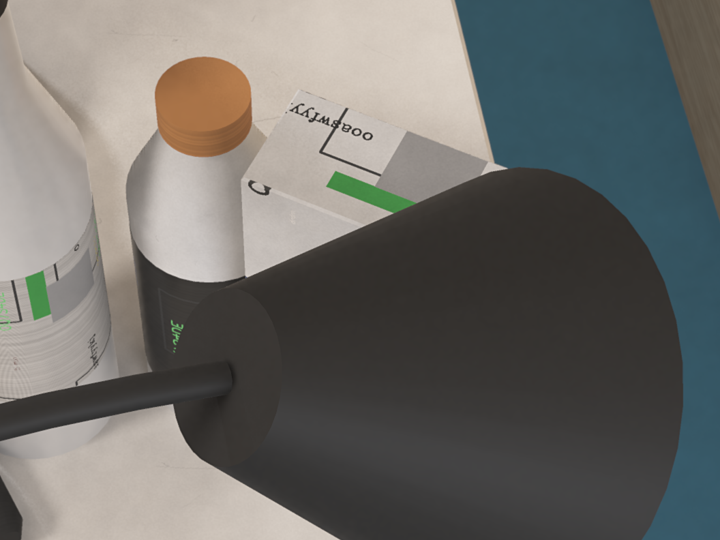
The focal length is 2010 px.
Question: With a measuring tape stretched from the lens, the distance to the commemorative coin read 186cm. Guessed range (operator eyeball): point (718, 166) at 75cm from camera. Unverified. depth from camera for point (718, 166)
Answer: Depth: 165cm.

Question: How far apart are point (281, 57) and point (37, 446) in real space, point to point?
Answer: Looks like 21cm.

